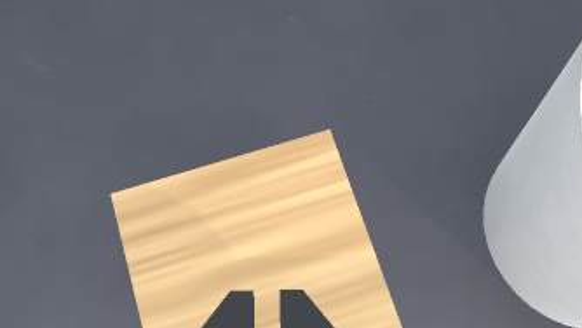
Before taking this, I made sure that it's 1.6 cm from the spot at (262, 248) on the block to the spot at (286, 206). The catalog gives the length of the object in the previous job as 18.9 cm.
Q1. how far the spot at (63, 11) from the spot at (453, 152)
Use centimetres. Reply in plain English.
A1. It comes to 20.2 cm.

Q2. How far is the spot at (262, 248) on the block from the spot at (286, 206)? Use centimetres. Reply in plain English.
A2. The stated value is 1.6 cm.

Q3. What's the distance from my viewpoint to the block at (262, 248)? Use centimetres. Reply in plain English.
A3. The camera is 21.6 cm from the block at (262, 248).

